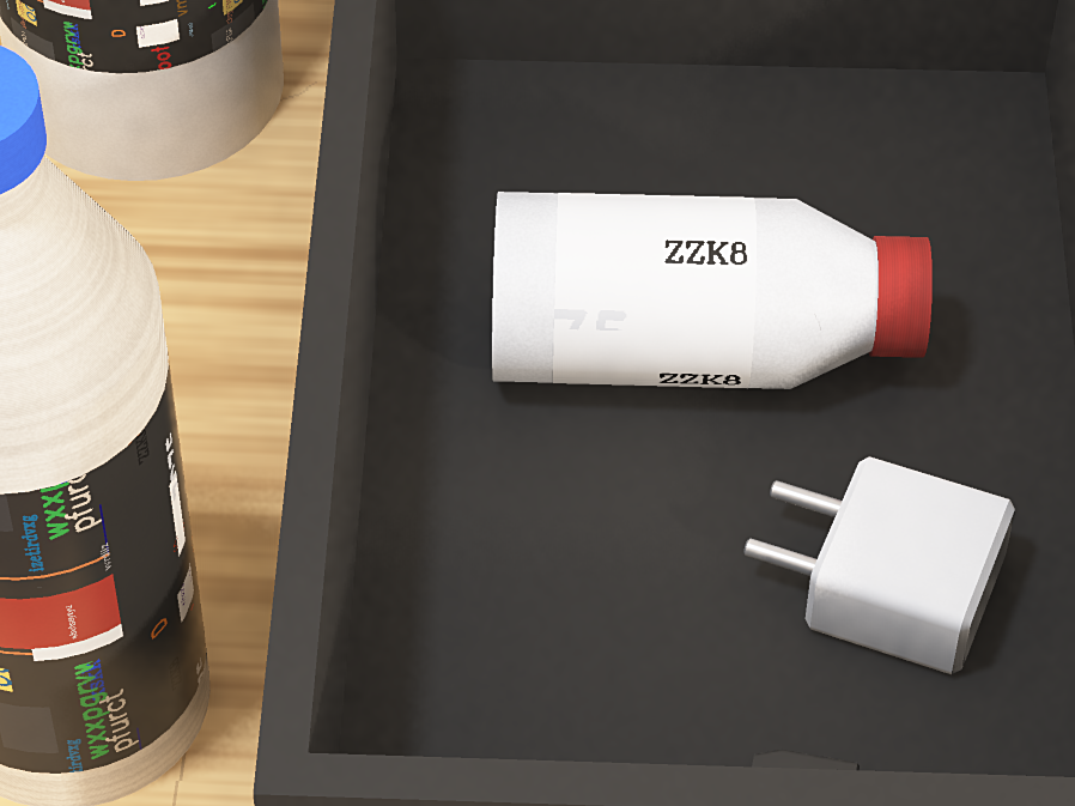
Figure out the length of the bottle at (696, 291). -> around 4.2 inches
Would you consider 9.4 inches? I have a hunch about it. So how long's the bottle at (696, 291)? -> around 4.2 inches
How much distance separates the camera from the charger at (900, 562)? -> around 27.9 inches
